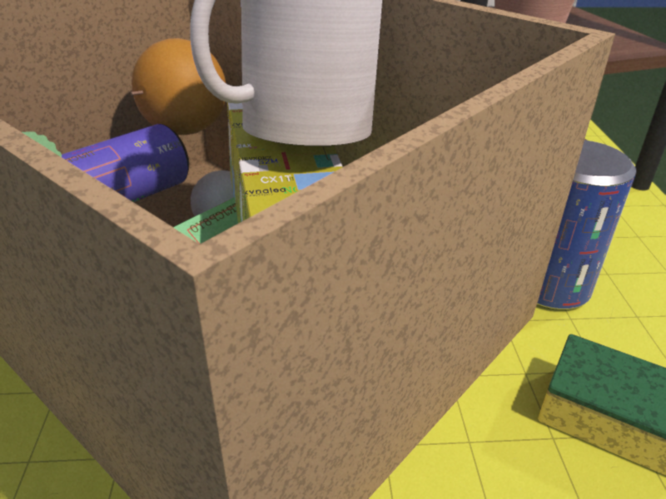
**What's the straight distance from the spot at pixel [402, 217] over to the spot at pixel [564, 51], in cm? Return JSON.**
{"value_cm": 15.5}

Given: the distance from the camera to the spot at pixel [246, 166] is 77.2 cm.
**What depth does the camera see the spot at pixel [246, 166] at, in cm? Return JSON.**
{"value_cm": 77.2}

